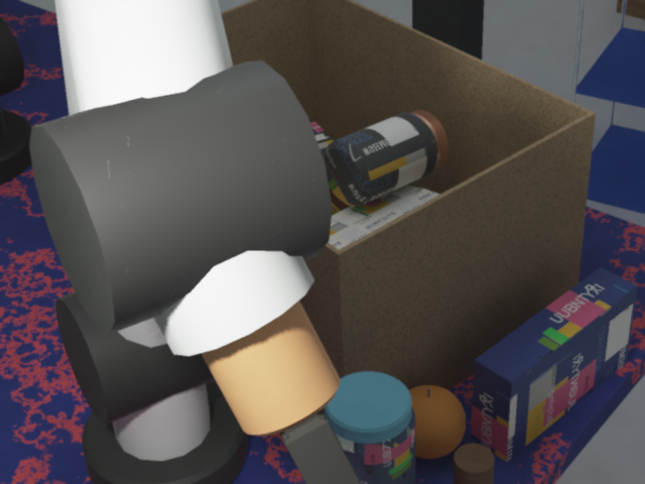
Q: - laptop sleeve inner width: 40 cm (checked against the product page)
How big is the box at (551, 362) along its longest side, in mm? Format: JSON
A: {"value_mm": 191}
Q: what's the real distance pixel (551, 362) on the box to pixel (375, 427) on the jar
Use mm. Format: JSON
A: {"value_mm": 220}
